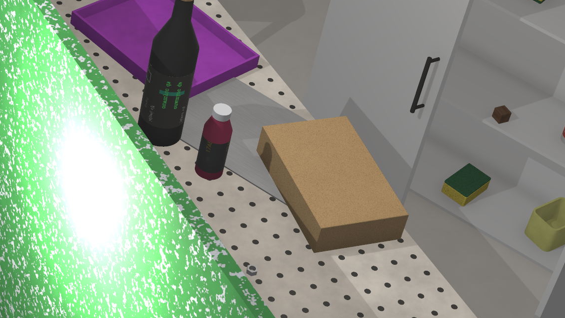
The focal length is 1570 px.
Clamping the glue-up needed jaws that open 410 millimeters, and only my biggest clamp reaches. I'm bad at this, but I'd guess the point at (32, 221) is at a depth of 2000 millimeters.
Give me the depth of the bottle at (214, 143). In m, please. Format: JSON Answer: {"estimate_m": 2.54}
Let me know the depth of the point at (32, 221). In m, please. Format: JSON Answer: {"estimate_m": 2.09}
